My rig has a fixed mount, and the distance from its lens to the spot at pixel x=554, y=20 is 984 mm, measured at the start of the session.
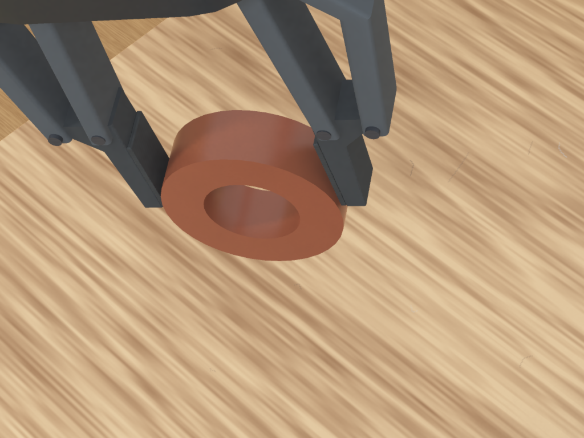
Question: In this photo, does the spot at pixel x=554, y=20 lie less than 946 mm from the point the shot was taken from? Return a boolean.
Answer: false

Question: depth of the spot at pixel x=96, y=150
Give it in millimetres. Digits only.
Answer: 965

